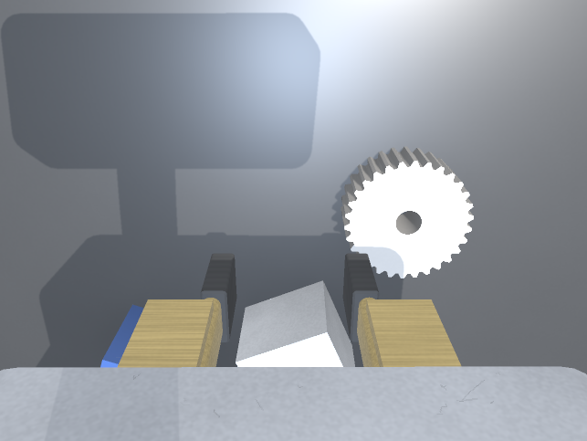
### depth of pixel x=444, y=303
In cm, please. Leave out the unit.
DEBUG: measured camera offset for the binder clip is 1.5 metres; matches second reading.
17.3

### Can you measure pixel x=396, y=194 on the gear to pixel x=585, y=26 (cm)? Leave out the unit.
6.8

